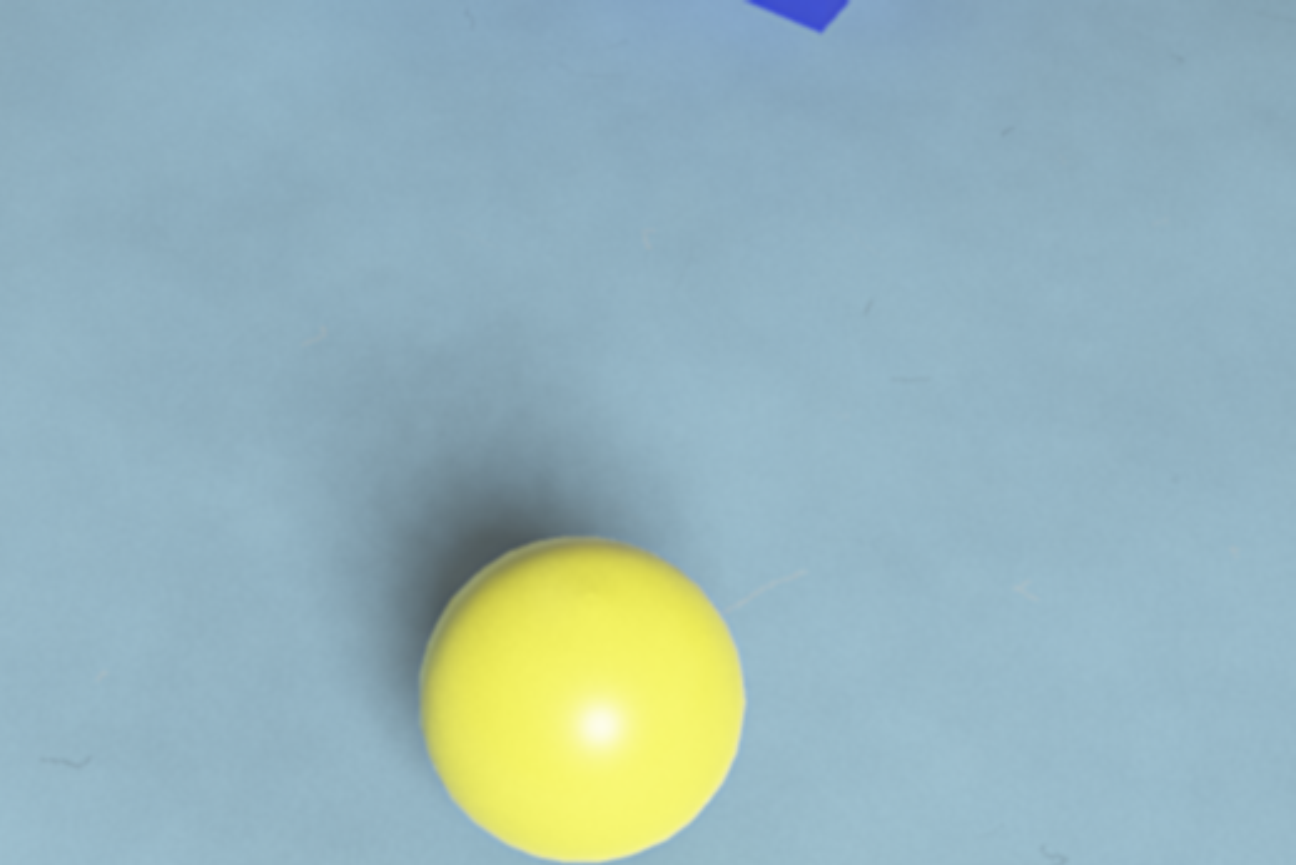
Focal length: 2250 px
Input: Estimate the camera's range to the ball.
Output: It's about 257 mm away.
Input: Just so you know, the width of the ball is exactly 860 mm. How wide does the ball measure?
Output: It looks closer to 38 mm, so I'd double-check that 860 mm.
